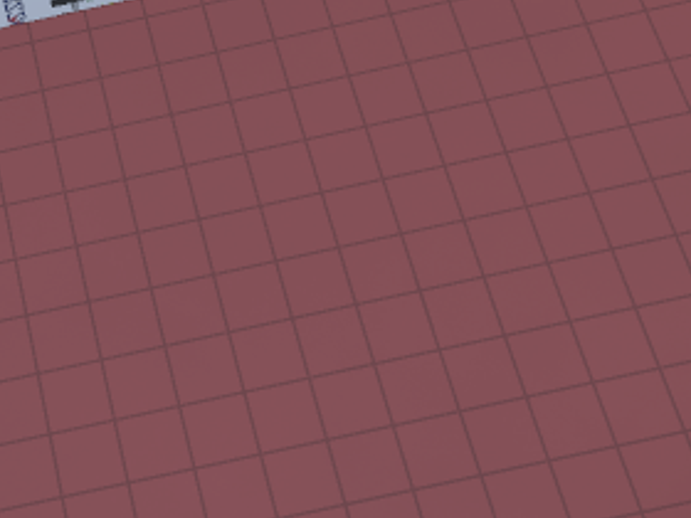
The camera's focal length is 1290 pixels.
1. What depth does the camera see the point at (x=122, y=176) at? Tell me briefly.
That's 11.9 in.
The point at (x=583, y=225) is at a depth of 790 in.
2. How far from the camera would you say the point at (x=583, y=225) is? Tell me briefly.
Roughly 12.1 in. The 790 in figure must have the wrong number or unit.
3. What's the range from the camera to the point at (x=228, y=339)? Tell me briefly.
It's roughly 11.3 in from the lens.
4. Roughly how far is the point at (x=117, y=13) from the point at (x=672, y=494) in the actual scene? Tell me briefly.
6.7 in or so.
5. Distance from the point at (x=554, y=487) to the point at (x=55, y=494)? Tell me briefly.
That's roughly 4.1 in.
